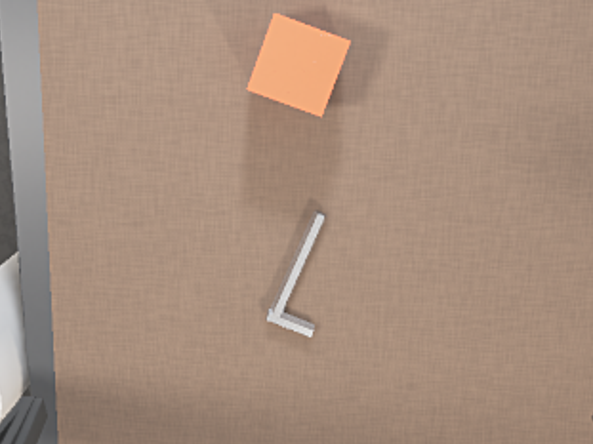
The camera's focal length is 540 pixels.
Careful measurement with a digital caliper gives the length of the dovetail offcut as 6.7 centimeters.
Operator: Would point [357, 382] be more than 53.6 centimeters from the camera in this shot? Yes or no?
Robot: no
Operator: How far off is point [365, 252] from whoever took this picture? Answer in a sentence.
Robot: It's roughly 38.3 centimeters from the lens.
